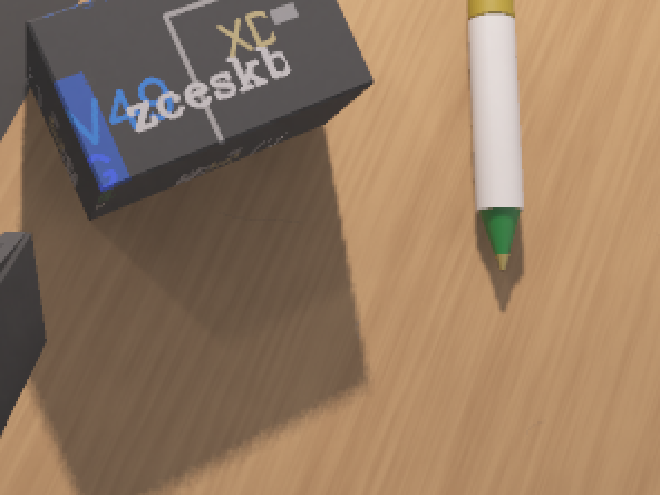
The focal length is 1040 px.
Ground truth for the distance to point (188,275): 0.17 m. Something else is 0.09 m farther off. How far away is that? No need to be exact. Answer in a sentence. Going by the figure you gave, it's 0.26 m.
